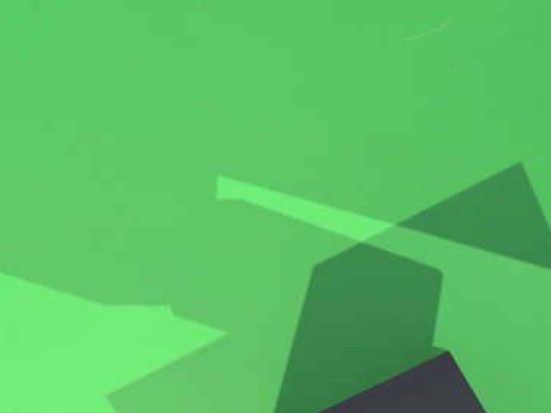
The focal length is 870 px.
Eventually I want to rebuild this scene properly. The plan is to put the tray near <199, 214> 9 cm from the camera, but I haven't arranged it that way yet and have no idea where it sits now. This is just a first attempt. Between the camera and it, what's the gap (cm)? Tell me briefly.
Approximately 10.9 centimetres.

